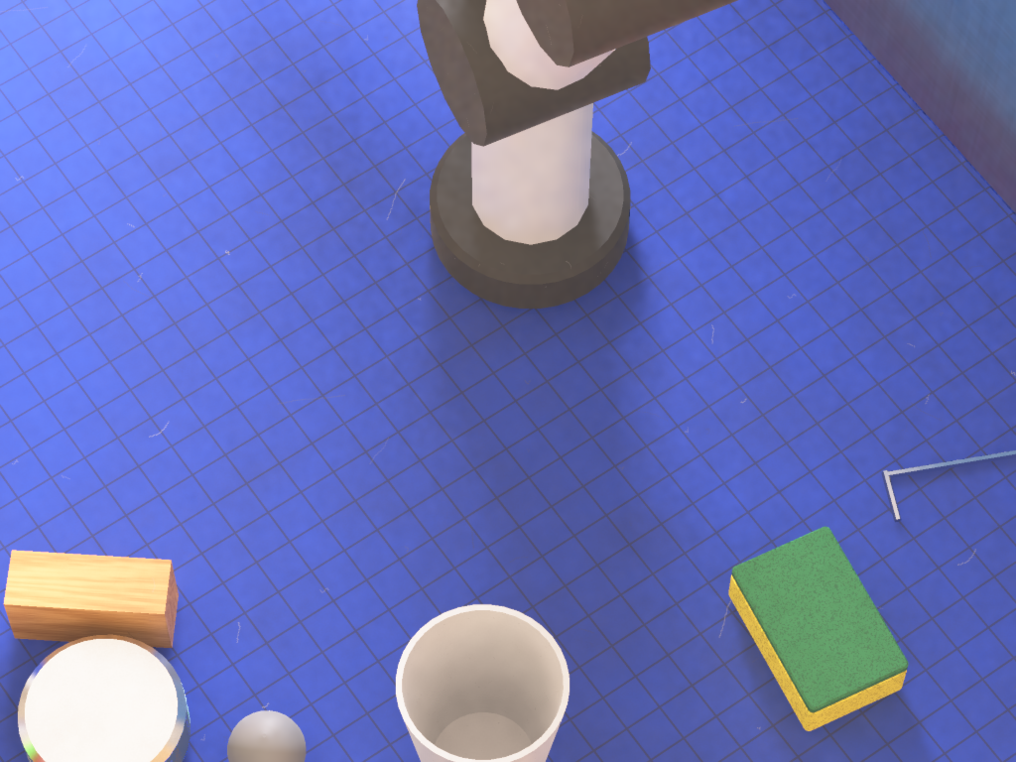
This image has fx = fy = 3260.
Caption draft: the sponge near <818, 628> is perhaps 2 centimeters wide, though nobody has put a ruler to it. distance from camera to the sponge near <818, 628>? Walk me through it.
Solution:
Real size ≈ 6.2 cm
Edges: (764, 657), (869, 598)
Size in pixels = √((869 - 764)² + (657 - 598)²) = 120 px
Distance from the camera = focal length · real size / size in pixels = 3260 · 6.2 / 120 = 168.4 cm
